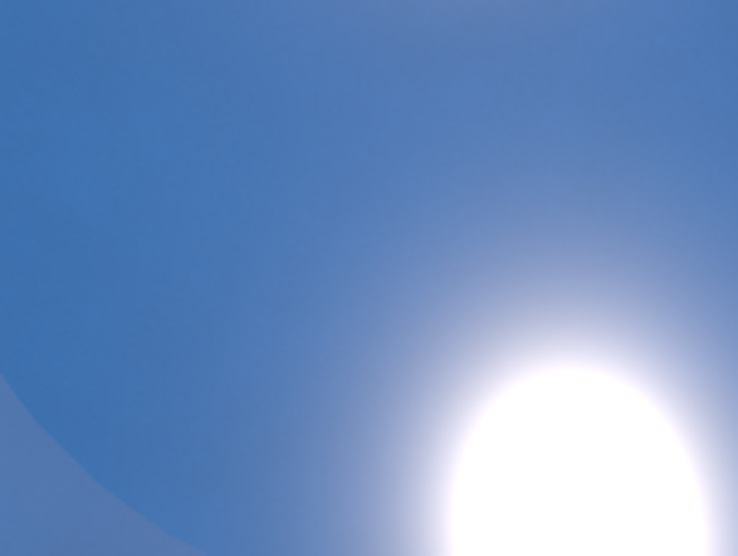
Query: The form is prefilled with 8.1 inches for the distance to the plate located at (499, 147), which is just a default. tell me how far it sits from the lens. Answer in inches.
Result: 6.5 inches.
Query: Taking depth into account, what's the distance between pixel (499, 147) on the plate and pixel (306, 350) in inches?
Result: 1.6 inches.
